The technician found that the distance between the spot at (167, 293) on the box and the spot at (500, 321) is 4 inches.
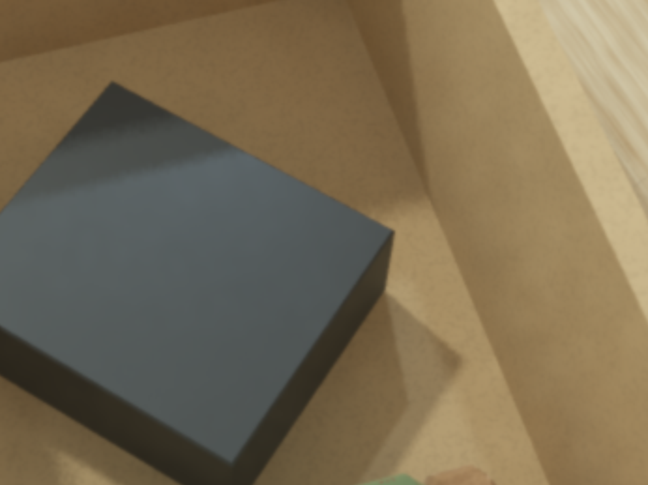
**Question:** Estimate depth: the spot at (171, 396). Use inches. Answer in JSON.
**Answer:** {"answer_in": 18}

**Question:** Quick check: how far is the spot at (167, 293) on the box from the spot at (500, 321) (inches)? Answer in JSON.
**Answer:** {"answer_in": 4}

